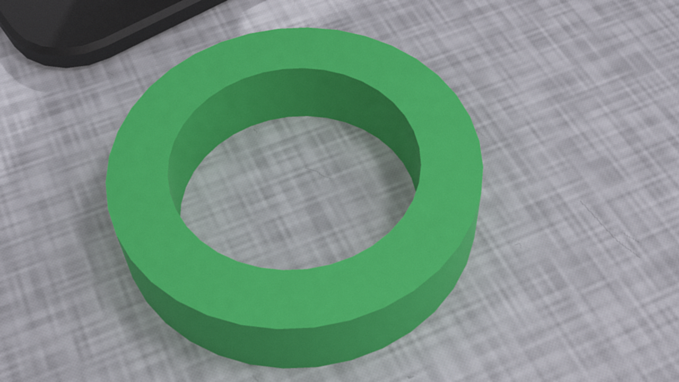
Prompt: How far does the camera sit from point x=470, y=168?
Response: 0.29 m

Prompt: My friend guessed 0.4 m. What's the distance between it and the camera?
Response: 0.29 m

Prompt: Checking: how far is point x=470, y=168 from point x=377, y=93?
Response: 0.04 m

